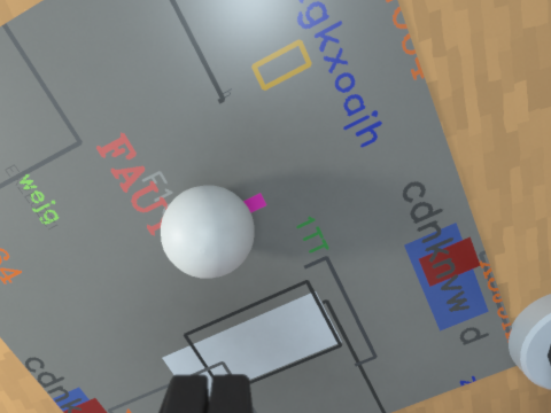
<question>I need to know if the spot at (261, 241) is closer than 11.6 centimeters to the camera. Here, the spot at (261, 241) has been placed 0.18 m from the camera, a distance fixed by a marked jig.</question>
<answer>no</answer>
